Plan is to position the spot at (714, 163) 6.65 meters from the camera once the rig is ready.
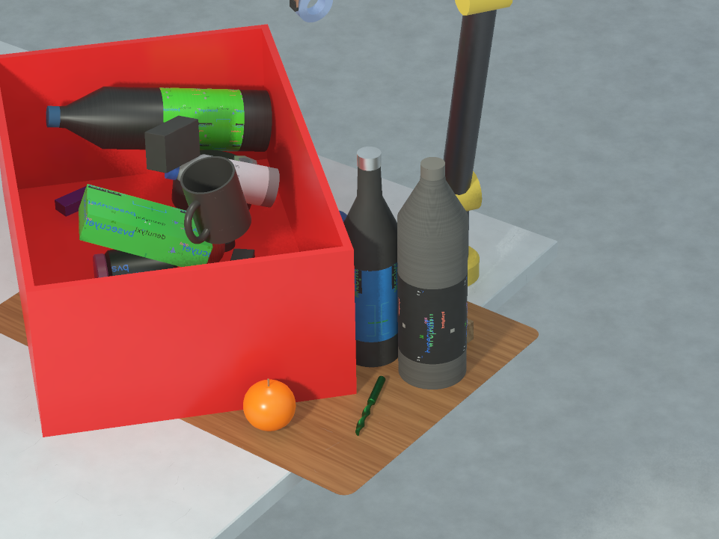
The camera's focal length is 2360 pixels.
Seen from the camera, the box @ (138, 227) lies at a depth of 3.06 meters.
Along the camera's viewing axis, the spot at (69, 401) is 2.91 meters out.
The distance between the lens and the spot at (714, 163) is 5.1 meters.
